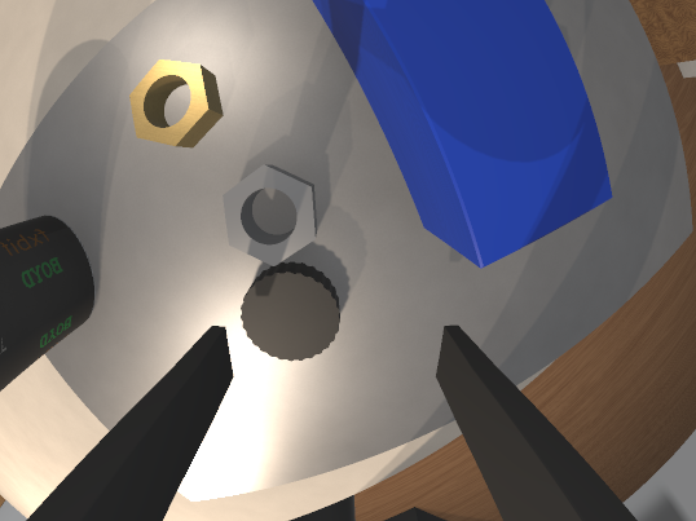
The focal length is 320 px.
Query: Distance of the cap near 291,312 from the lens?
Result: 12.3 cm
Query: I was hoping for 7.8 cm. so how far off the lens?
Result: 12.3 cm
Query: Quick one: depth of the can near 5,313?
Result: 6.5 cm
